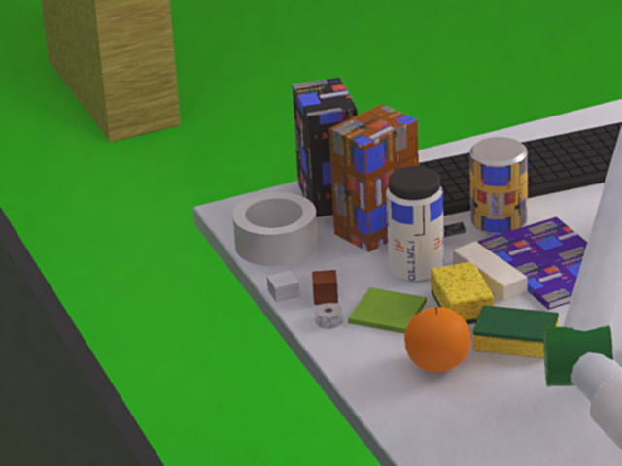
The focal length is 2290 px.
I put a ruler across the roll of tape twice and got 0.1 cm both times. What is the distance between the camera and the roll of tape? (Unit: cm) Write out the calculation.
0.1 cm can't be right, so I'll go by the picture.
True size: about 10.5 cm
Endpoints: (234, 232), (316, 226)
Apparent size = sqrt((316 - 234)^2 + (232 - 226)^2) = 82 px
Distance from the camera = focal length * true size / apparent size = 2290 * 10.5 / 82 = 293.2 cm
